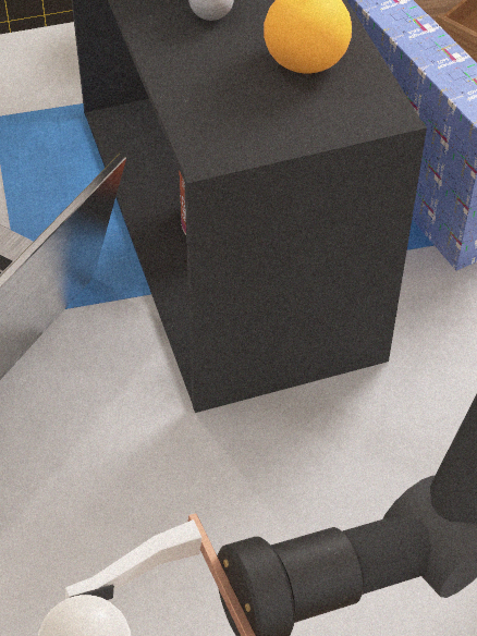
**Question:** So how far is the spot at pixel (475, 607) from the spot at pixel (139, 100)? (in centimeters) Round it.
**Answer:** ~72 centimeters

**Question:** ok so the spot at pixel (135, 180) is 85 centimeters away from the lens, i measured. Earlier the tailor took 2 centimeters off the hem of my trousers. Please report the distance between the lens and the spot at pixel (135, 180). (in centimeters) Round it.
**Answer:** 85 centimeters

